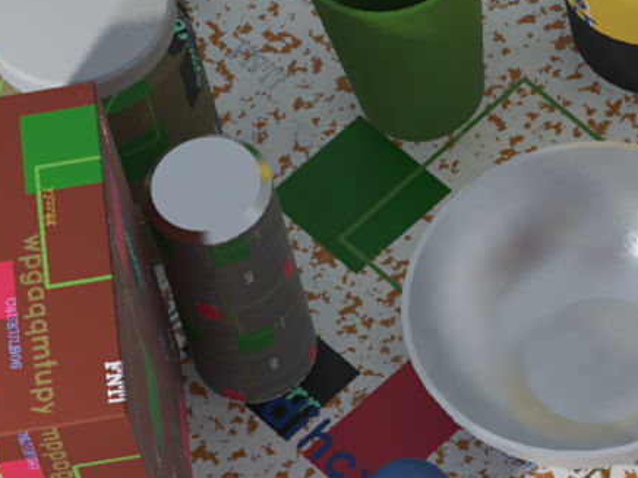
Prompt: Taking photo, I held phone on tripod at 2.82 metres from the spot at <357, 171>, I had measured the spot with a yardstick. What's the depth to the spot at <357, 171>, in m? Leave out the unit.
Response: 2.82

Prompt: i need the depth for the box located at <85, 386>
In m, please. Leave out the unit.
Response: 2.52

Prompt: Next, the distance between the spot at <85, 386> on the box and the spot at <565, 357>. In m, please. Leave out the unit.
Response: 0.3

